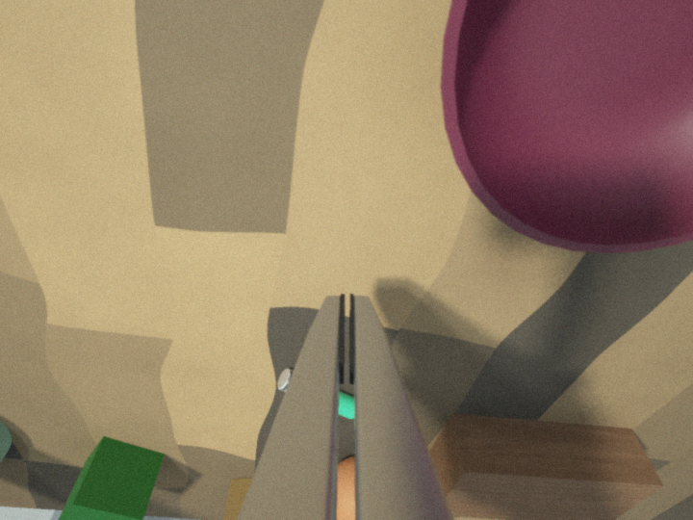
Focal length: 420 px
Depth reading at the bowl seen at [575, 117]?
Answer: Approx. 5 inches
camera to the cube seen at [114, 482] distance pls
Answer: Approx. 9.3 inches
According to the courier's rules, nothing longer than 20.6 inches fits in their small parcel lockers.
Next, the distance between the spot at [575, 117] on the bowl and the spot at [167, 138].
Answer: Approx. 4.9 inches
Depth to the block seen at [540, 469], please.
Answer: Approx. 8.6 inches
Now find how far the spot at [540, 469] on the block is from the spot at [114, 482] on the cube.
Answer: Approx. 9.1 inches
